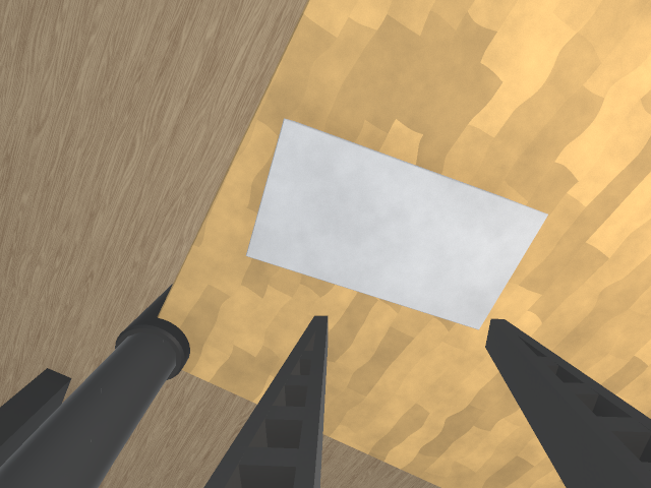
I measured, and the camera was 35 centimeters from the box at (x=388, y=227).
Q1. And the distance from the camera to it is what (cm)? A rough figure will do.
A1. 35 centimeters

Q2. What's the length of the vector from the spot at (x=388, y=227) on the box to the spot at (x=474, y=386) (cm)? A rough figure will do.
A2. Approx. 38 centimeters

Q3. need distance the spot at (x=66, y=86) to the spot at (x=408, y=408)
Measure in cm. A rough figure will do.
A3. Approx. 178 centimeters

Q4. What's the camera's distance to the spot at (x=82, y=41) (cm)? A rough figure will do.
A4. Approx. 130 centimeters

